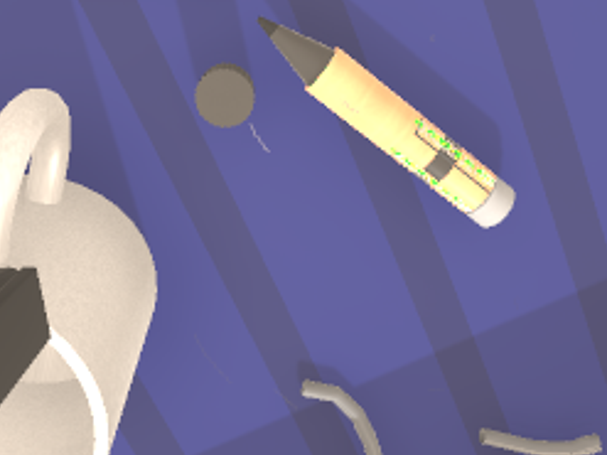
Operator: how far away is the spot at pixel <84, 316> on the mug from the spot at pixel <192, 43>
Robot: Around 9.3 cm.
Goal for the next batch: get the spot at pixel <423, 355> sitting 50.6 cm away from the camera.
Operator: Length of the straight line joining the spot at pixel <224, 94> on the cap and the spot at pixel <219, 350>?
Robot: Around 9.7 cm.
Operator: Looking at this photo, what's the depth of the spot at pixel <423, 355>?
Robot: Around 25.8 cm.
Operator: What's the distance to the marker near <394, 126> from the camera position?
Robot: Around 21.1 cm.
